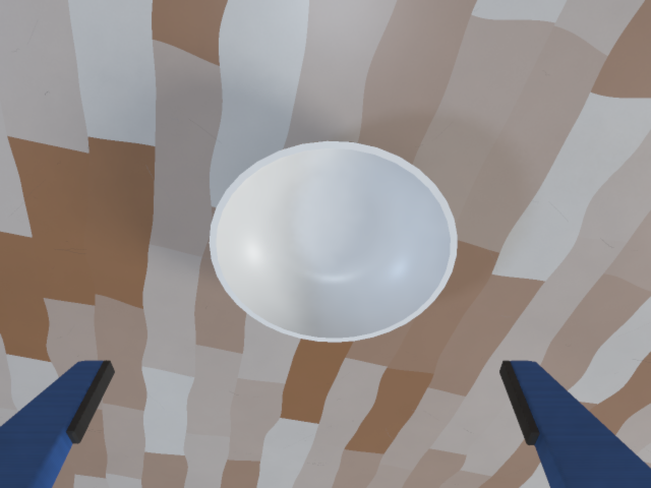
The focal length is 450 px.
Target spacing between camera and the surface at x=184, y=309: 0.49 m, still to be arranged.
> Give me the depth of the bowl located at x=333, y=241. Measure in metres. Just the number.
0.231
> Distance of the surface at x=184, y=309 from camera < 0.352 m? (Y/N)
Y.
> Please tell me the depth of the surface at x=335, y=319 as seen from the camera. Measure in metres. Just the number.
0.241
